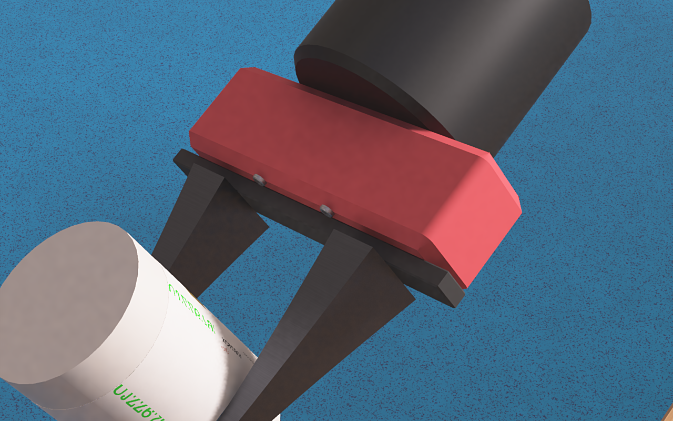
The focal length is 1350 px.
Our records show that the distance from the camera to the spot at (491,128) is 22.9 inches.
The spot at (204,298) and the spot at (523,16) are 101.5 inches apart.
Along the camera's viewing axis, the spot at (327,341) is 21.5 inches out.
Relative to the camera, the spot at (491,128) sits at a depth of 22.9 inches.
